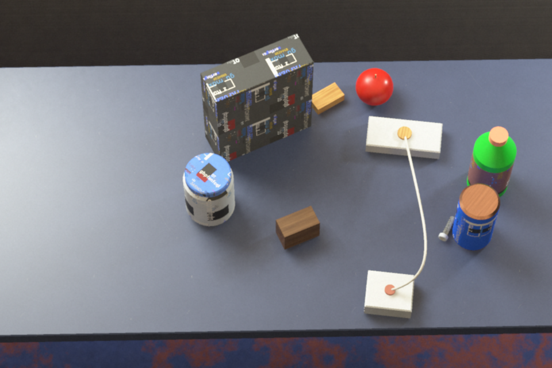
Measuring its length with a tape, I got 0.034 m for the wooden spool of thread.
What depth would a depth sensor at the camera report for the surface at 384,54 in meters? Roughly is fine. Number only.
3.4
